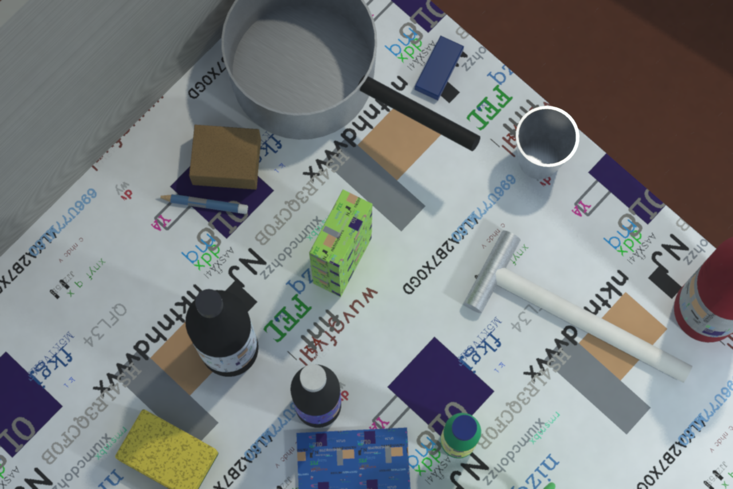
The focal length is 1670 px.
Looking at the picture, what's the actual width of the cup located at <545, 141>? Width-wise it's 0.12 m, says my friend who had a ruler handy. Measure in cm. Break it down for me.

Physical span ≈ 12.0 cm (as stated)
There's nothing to calculate: the width is 12.0 cm.
